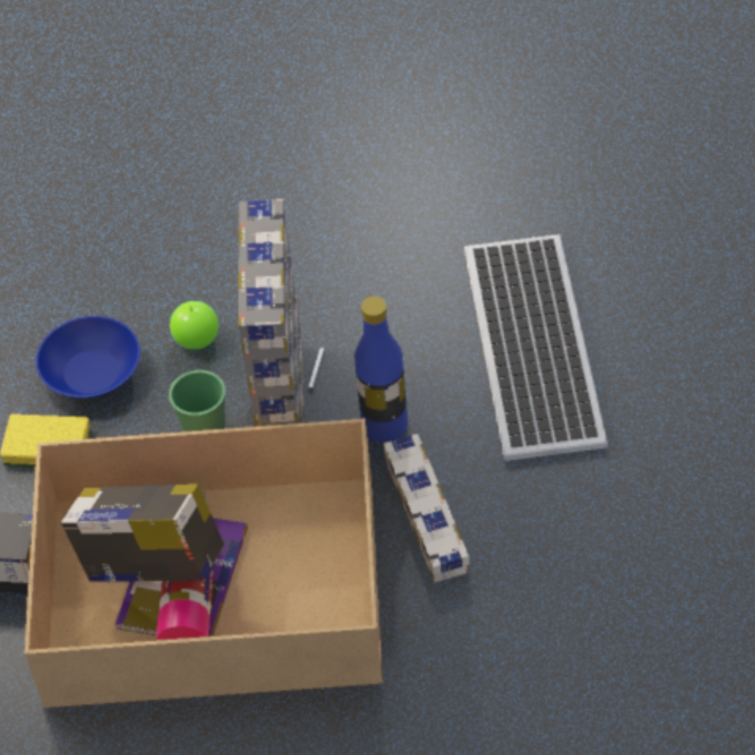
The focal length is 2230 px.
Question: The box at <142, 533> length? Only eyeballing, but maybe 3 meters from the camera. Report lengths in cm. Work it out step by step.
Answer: Distance from the camera ≈ 261.7 cm
Edges: (67, 534), (218, 532)
Apparent size = √((218 − 67)² + (534 − 532)²) = 151 px
True size = distance from the camera × apparent size ÷ focal length = 261.7 × 151 ÷ 2230 = 17.7 cm
